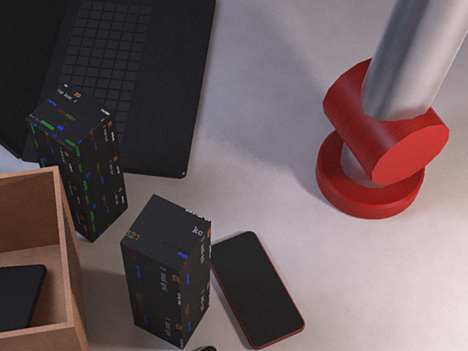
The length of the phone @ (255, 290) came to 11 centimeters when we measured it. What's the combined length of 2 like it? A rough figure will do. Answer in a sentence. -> It works out to 22 centimeters.
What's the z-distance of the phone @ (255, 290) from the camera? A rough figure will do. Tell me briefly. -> 75 centimeters.
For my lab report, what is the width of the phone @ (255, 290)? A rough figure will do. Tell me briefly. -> 5 centimeters
